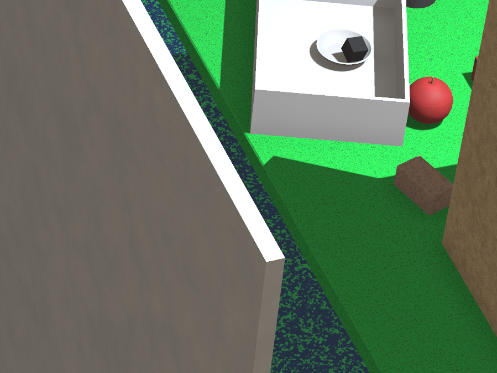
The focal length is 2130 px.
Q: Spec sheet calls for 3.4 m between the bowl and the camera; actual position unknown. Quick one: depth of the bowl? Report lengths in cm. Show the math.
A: Physical size ≈ 7.6 cm
Edge pixels: (317, 47), (372, 47)
Size in pixels = 372 - 317 = 55 px
Distance from the camera = focal length · physical size / size in pixels = 2130 · 7.6 / 55 = 294.3 cm
